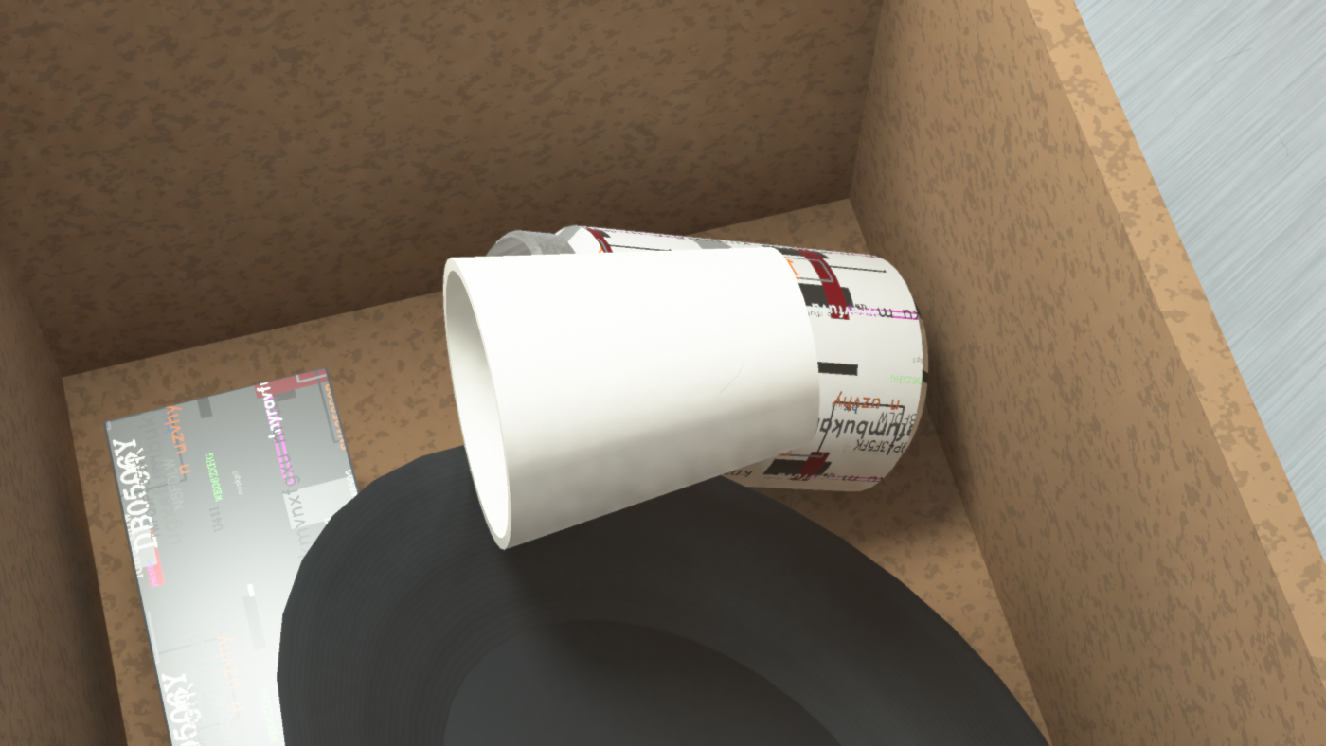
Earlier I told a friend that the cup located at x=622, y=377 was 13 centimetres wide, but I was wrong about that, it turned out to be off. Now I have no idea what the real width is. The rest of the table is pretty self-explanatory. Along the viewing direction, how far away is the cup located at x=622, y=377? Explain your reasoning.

Physical size ≈ 6.0 cm
Opposite edges: (612, 253), (658, 495)
Apparent size = √((658 - 612)² + (495 - 253)²) = 246 px
Focal length ≈ 2320 px
Depth = focal length × physical size / apparent size = 2320 × 6.0 / 246 = 56.6 cm
